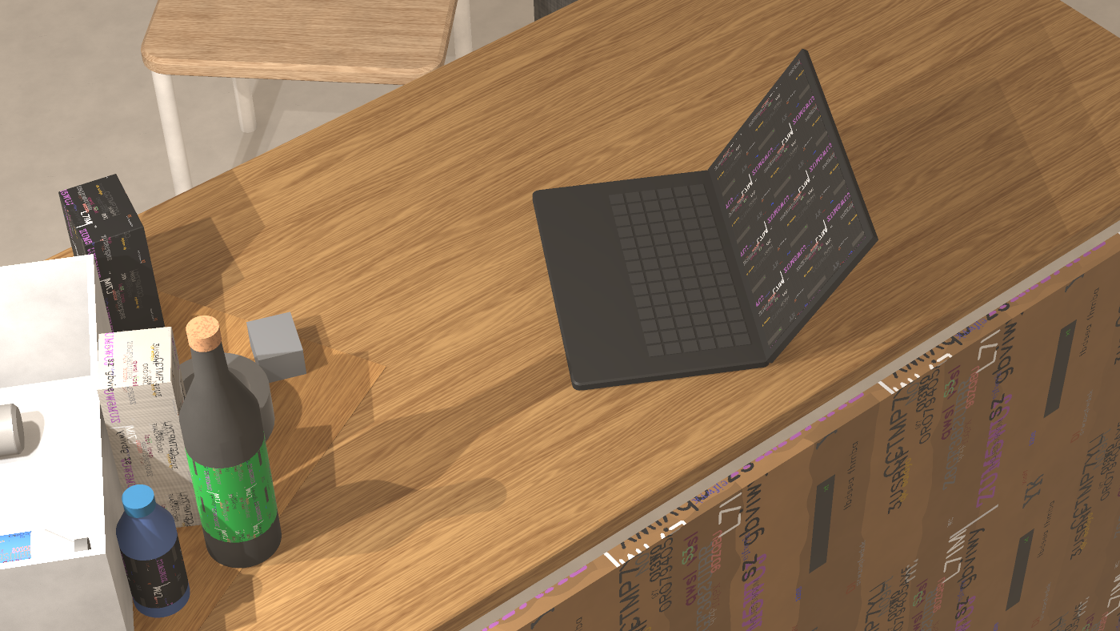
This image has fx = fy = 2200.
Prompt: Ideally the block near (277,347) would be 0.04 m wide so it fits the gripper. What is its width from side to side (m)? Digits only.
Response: 0.05

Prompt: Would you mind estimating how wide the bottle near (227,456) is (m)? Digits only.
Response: 0.07

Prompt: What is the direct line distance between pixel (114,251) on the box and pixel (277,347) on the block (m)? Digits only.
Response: 0.2

